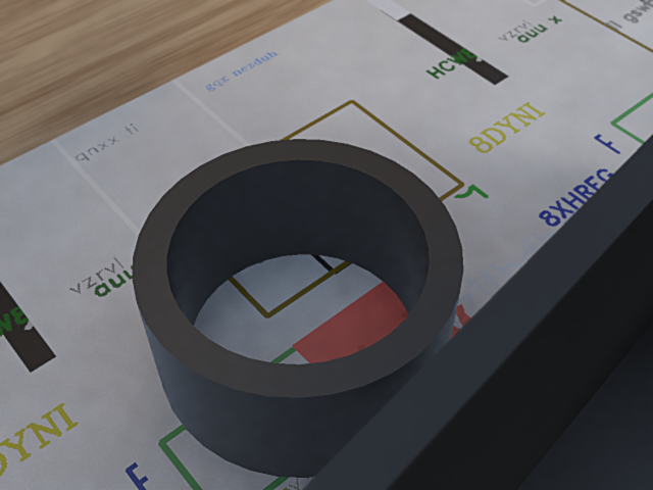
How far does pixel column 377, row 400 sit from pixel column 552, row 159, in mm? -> ~155 mm
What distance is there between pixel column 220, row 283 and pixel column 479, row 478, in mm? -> ~139 mm
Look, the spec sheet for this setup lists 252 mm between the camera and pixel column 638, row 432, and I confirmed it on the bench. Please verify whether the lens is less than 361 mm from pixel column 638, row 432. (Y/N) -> Y
